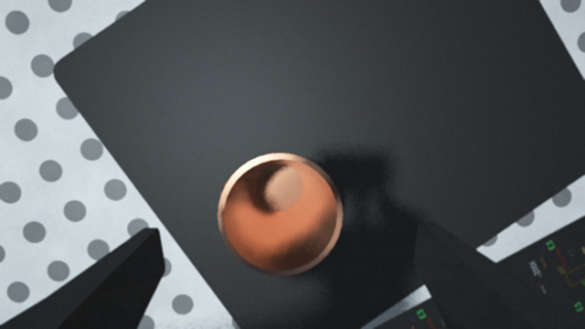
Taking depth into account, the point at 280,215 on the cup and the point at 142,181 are 4.8 inches apart.
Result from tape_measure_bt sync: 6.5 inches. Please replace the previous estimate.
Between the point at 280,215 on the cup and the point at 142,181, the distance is 6.5 inches.
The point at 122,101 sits 13.8 inches from the camera.
